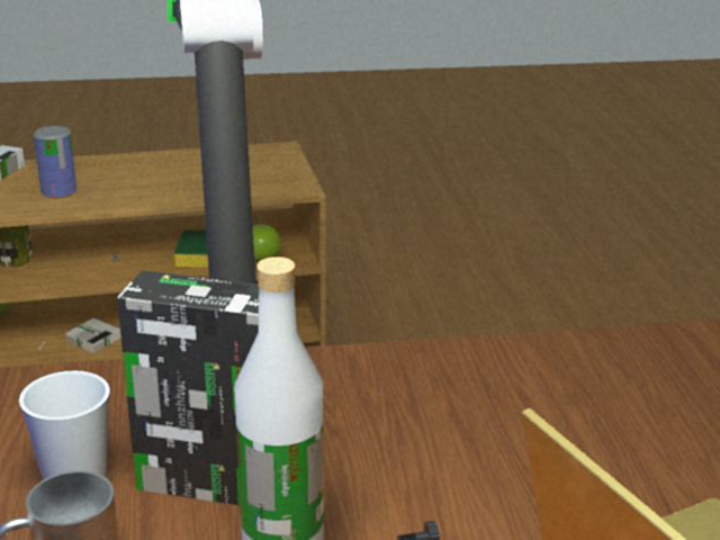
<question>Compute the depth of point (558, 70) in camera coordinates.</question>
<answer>approx. 5537 millimetres</answer>
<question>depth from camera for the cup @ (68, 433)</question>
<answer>approx. 1033 millimetres</answer>
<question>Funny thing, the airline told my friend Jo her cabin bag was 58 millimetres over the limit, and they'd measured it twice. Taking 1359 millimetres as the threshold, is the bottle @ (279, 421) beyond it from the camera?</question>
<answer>no</answer>
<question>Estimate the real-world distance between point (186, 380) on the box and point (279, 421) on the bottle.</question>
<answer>approx. 154 millimetres</answer>
